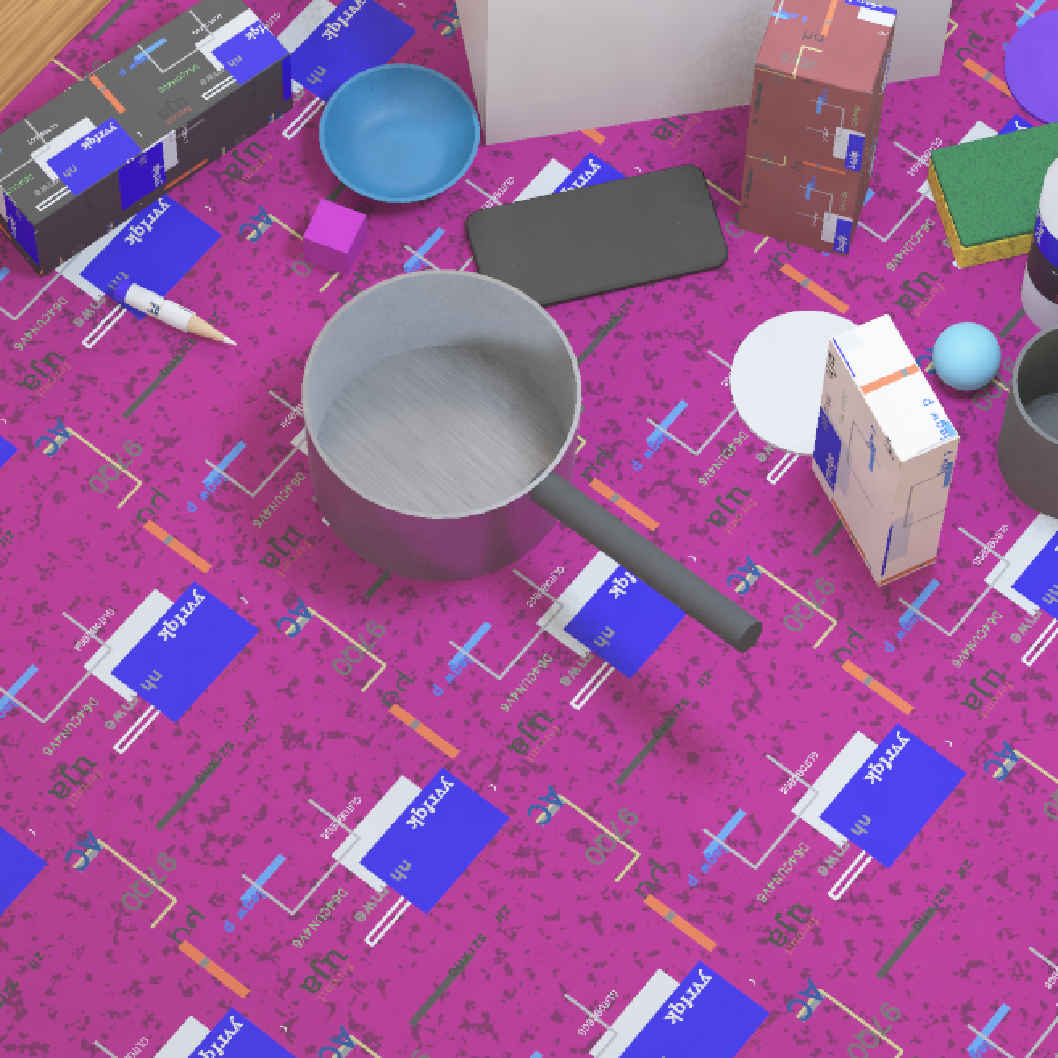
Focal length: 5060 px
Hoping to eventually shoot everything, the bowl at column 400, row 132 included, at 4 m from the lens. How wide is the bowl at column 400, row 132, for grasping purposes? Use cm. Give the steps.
Depth ≈ 324.4 cm
Edge pixels: (319, 133), (479, 133)
Size in pixels = 479 - 319 = 160 px
Actual size = depth × size in pixels / focal length = 324.4 × 160 / 5060 = 10.3 cm
